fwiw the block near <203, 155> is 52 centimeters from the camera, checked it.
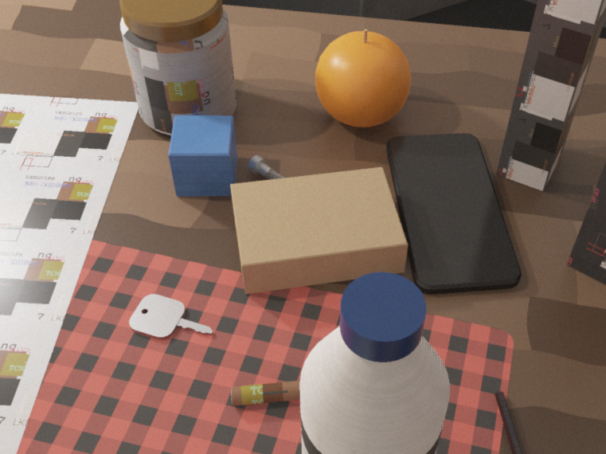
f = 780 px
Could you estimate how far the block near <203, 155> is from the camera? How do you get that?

Distance from the camera = 52.0 cm (as stated)
There's nothing to calculate: the depth is 52.0 cm.
